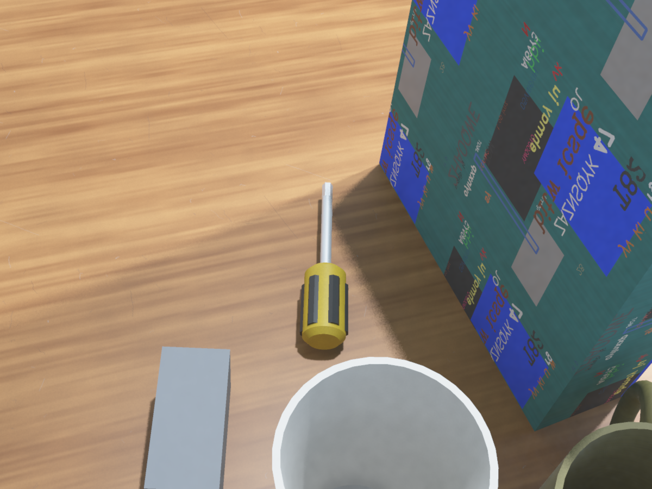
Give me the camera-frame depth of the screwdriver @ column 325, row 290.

45.3 cm

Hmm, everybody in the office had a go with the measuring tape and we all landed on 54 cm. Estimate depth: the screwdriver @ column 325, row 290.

54 cm

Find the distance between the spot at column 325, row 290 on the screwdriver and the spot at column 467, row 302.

9.6 cm

